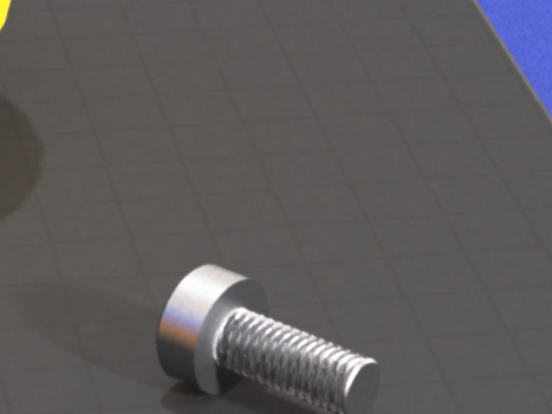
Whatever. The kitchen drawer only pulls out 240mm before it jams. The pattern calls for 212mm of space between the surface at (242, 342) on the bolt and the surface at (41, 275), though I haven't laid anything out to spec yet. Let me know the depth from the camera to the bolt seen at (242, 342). 383mm or so.
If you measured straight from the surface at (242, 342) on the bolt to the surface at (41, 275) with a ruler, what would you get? The distance is about 44mm.
